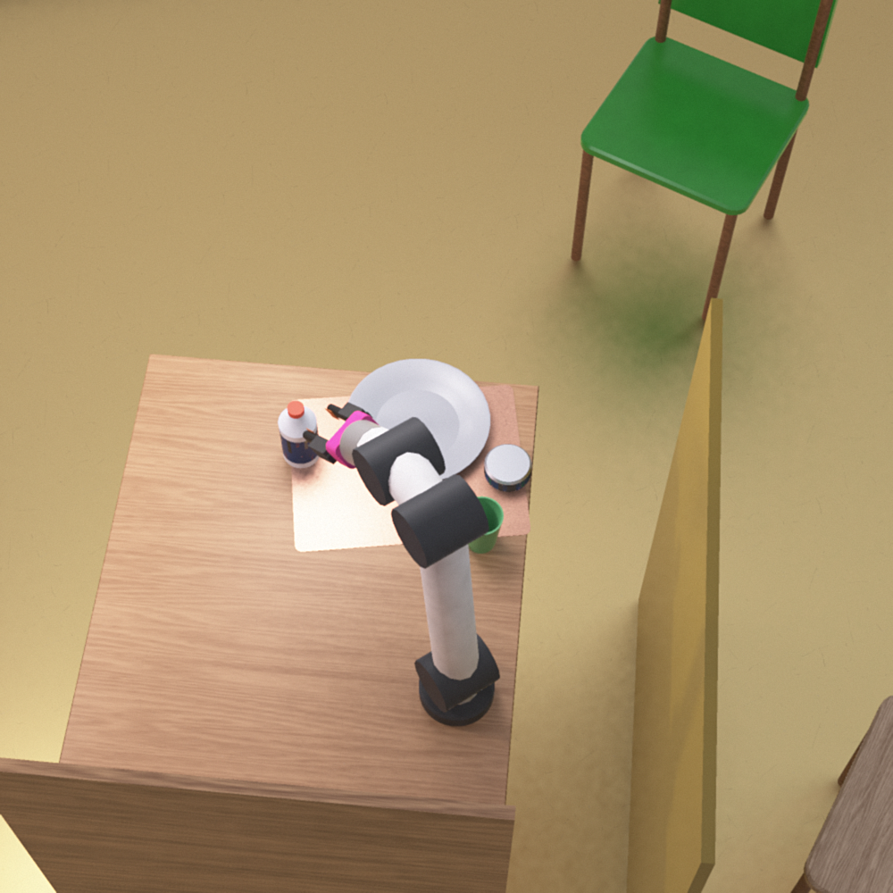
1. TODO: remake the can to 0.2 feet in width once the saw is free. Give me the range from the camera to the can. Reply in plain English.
I'd say 9.8 feet.
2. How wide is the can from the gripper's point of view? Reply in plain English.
0.3 feet or so.
